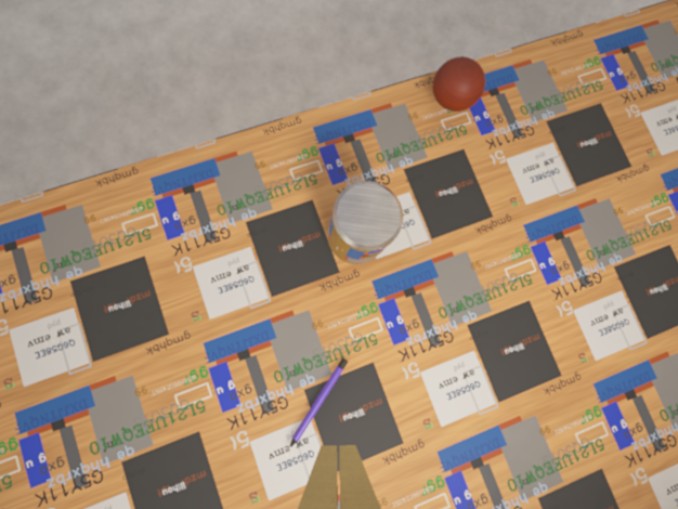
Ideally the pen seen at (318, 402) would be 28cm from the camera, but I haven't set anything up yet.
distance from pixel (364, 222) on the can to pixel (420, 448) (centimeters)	28
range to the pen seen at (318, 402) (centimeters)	50
